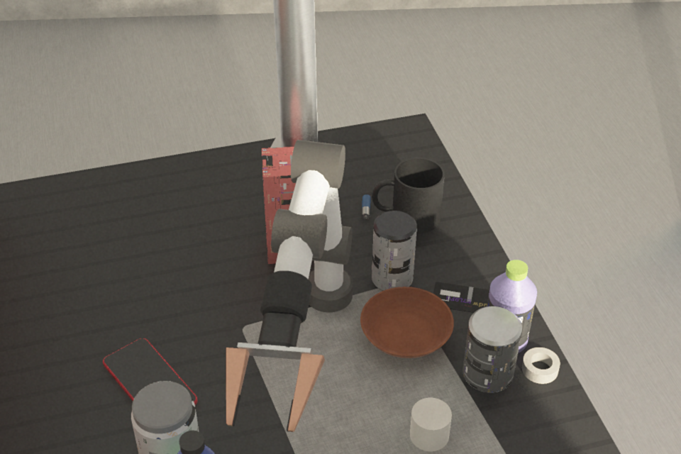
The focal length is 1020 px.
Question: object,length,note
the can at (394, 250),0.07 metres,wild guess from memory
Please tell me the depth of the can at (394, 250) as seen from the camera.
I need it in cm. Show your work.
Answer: True span ~ 12.3 cm
Edges: (393, 287), (395, 210)
Span in pixels = sqrt((395 - 393)**2 + (287 - 210)**2) = 77 px
Distance from the camera = focal length * true span / span in pixels = 1020 * 12.3 / 77 = 162.9 cm
